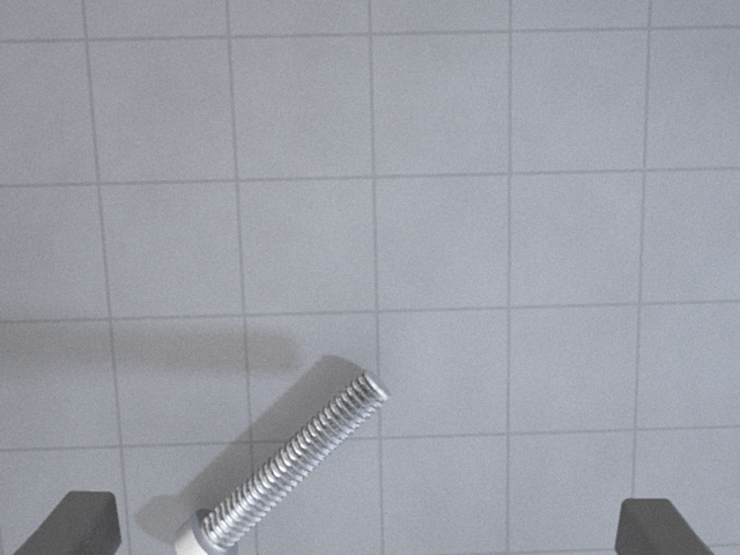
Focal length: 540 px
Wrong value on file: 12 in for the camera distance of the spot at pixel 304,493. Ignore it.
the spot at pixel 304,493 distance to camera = 7 in.
